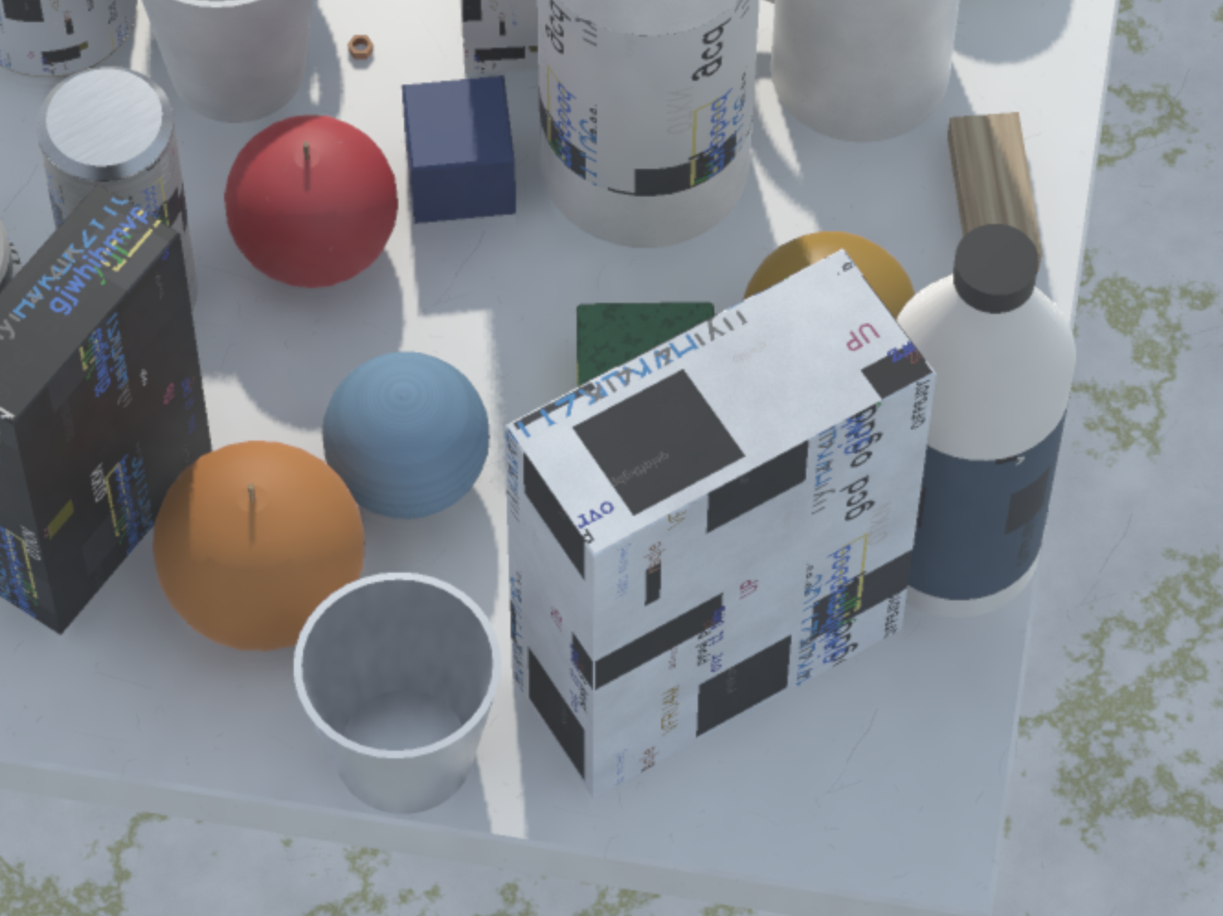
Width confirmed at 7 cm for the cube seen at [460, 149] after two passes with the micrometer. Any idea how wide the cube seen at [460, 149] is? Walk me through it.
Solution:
Actual size ≈ 7.0 cm (your figure)
No estimate is needed, so the answer is 7.0 cm.
